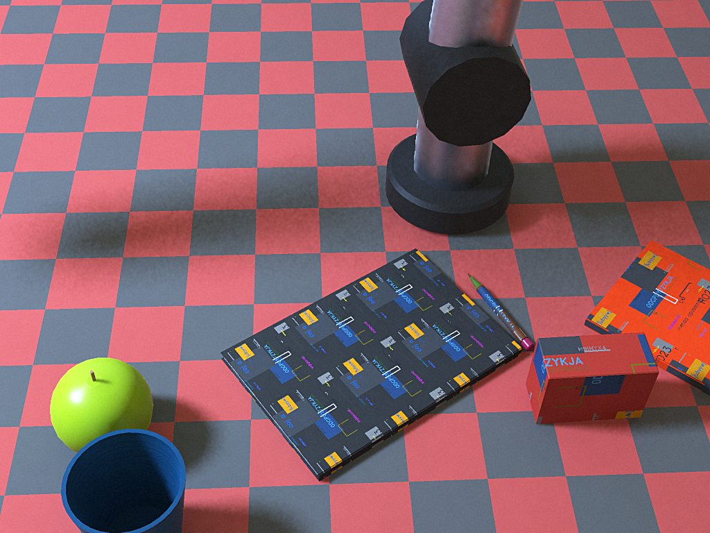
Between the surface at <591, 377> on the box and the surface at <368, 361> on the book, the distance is 17.9 centimetres.
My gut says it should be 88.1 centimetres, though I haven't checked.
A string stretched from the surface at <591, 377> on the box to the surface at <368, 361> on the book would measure 17.9 centimetres.
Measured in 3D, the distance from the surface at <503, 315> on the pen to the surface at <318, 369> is 16.8 centimetres.
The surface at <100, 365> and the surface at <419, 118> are 35.6 centimetres apart.
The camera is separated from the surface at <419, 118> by 86.4 centimetres.
